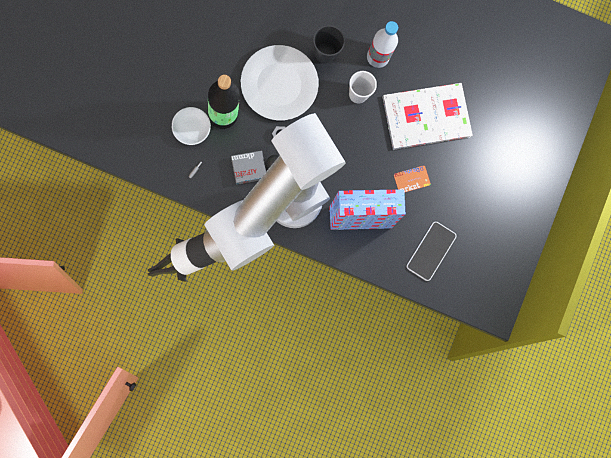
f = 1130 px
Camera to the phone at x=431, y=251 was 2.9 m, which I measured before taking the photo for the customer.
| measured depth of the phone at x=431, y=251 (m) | 2.9 |
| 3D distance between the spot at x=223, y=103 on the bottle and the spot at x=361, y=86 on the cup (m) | 0.43 |
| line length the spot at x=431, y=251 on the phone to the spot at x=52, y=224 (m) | 1.31 |
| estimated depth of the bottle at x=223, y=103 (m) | 2.71 |
